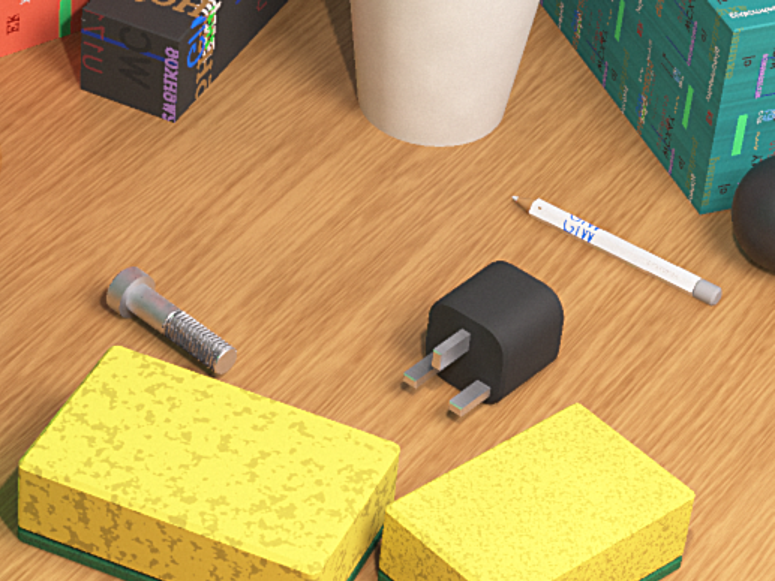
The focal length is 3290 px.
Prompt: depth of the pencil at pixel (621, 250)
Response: 51.2 inches

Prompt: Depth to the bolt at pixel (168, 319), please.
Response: 48.8 inches

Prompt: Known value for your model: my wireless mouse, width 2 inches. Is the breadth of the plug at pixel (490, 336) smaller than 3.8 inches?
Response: yes

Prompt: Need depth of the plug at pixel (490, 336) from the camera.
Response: 47.7 inches

